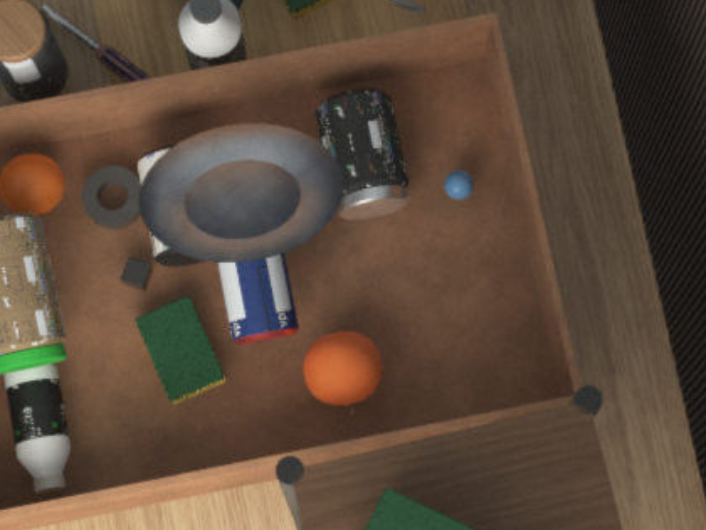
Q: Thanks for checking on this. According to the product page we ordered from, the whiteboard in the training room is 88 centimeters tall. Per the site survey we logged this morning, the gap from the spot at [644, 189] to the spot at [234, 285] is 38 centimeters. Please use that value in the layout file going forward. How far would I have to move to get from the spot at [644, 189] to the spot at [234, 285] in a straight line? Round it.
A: 38 centimeters
